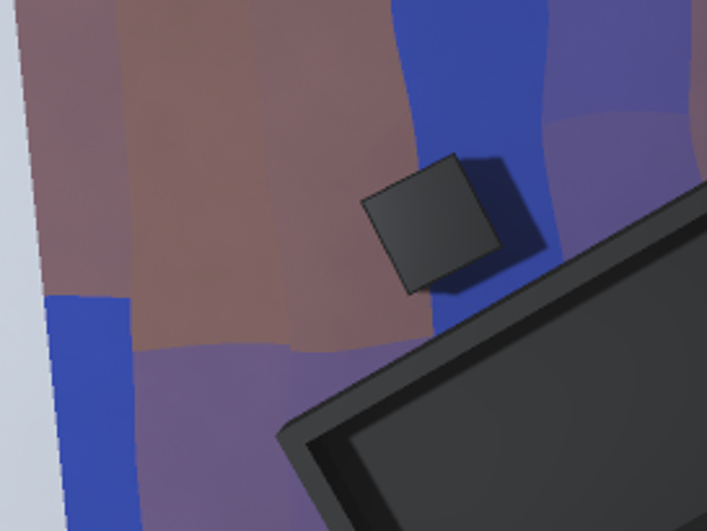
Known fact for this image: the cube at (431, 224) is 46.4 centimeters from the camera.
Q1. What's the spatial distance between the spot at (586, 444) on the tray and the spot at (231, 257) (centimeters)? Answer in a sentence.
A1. It comes to 16.5 centimeters.

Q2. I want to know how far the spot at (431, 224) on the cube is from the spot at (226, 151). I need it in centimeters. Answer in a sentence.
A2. It comes to 10 centimeters.

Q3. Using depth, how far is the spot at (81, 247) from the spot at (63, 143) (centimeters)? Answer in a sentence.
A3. I get 4.3 centimeters.

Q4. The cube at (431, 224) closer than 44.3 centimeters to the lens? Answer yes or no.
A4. No.

